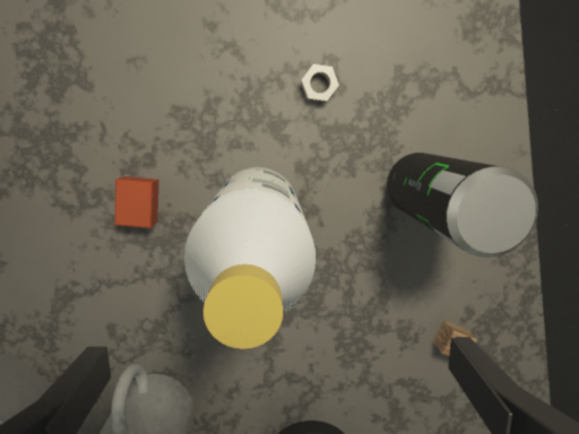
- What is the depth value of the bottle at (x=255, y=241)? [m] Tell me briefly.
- I'd estimate 0.19 meters.
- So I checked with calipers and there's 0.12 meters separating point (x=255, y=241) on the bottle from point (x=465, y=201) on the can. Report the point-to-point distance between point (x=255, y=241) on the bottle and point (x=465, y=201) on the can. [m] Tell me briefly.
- It's 0.12 meters, as stated.
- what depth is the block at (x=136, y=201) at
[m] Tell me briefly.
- Depth: 0.33 meters.
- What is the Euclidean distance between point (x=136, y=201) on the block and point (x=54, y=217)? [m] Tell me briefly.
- I get 0.08 meters.
